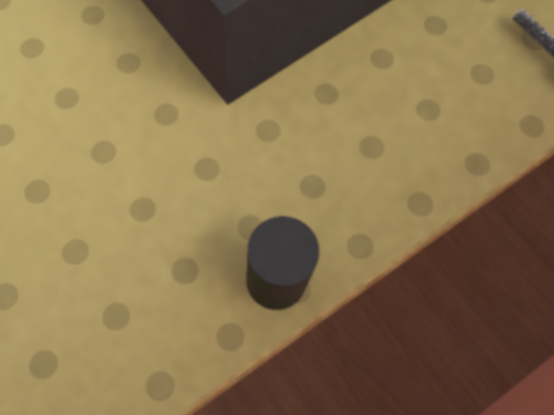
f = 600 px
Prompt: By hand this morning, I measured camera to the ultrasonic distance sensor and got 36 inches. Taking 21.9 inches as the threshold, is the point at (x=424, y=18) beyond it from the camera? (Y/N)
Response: N

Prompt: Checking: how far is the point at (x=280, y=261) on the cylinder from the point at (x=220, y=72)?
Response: 4.5 inches

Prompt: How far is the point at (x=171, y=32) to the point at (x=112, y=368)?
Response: 7.2 inches

